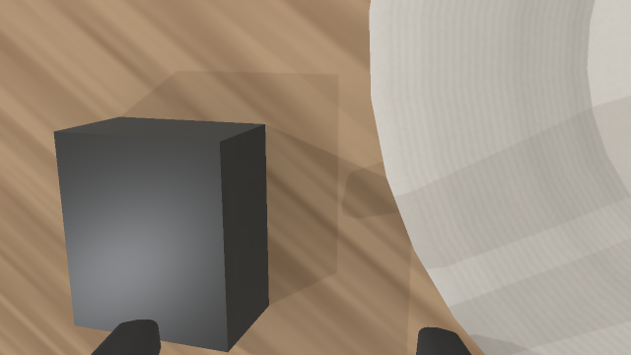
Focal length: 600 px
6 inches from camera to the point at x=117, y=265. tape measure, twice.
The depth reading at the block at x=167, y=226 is 6 inches.
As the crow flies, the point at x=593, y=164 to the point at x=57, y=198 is 6 inches.
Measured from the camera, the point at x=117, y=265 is 6 inches away.
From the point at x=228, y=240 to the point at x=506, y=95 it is 3 inches.
